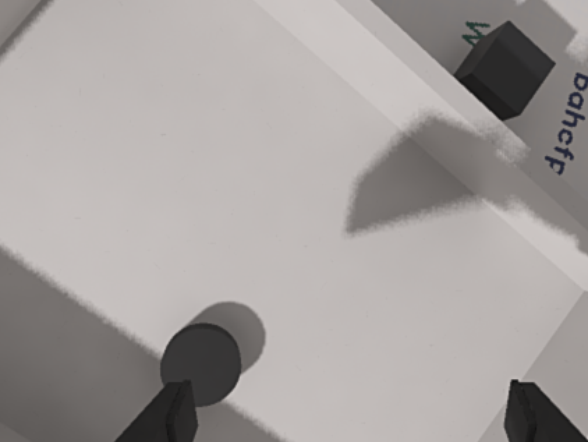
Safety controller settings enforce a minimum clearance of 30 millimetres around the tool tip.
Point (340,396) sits 220 millimetres from the camera.
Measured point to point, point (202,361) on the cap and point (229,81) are 105 millimetres apart.
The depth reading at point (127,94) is 207 millimetres.
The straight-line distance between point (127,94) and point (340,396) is 142 millimetres.
